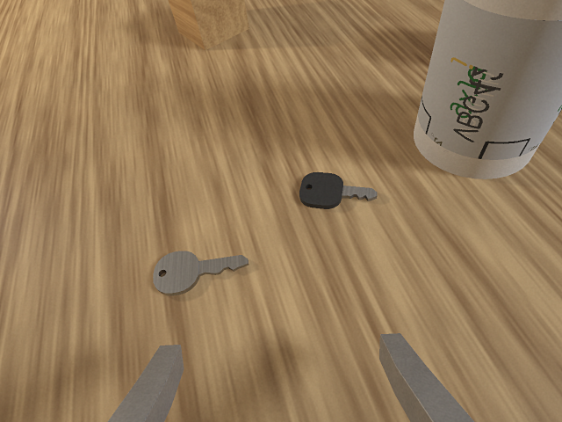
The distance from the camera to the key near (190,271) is 7.1in.
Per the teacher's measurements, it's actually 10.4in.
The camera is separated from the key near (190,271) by 10.4in.
